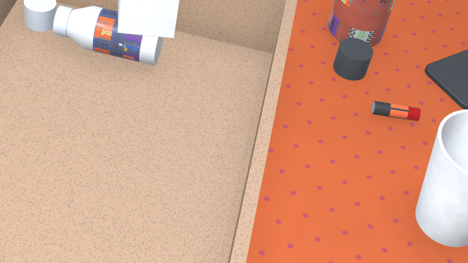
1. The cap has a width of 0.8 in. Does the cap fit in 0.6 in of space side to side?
nope
